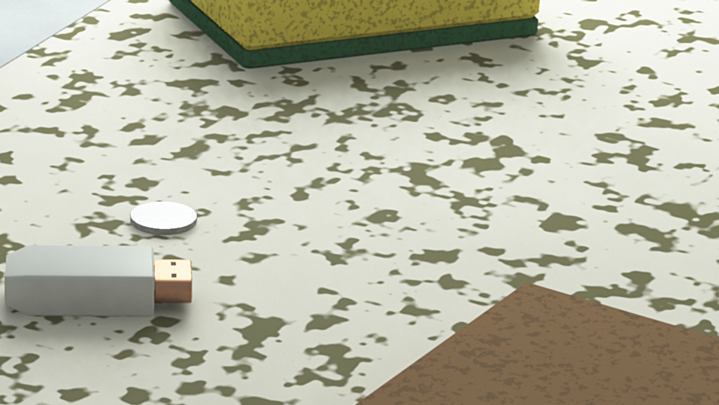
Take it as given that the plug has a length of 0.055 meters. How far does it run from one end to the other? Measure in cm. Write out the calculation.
Real size ≈ 5.5 cm (given)
There's nothing to calculate: the length is 5.5 cm.
